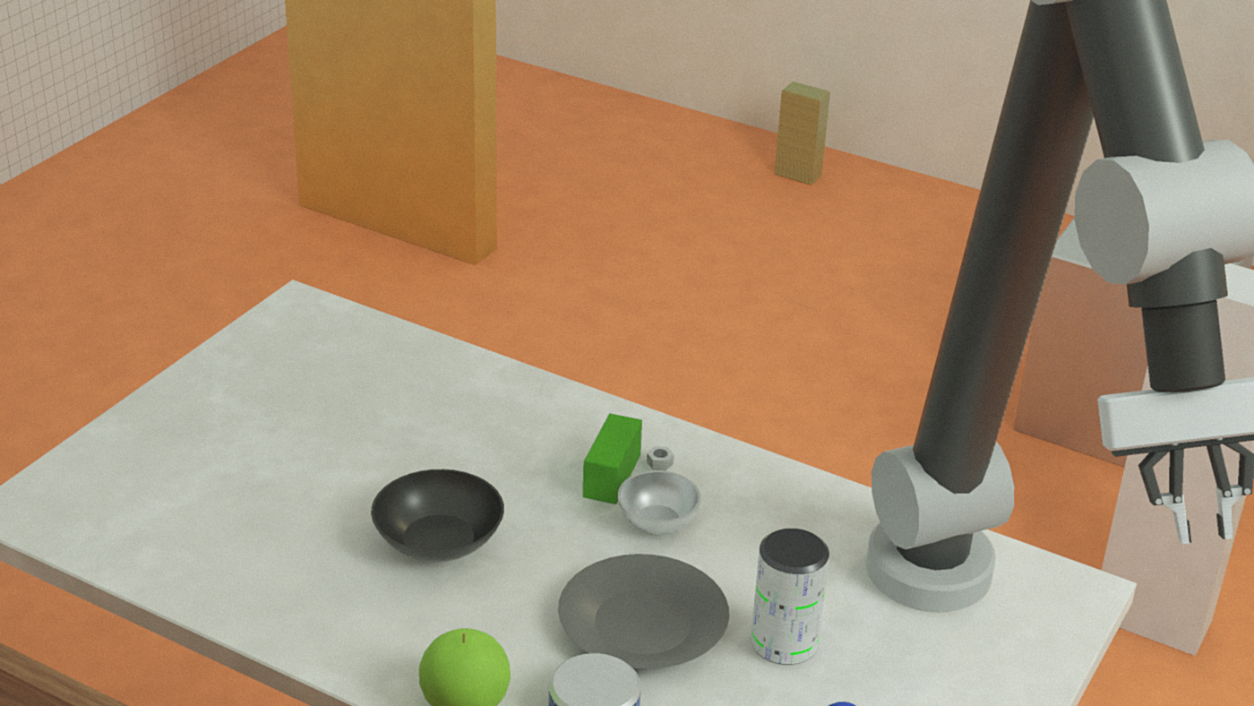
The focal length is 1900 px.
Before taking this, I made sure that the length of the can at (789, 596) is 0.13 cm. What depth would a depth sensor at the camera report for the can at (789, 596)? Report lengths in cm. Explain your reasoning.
0.13 cm can't be right, so I'll go by the picture.
Physical size: about 13.3 cm
Edges: (783, 664), (796, 529)
Size in pixels = sqrt((796 - 783)^2 + (664 - 529)^2) = 136 px
Distance = focal length * physical size / size in pixels = 1900 * 13.3 / 136 = 185.8 cm
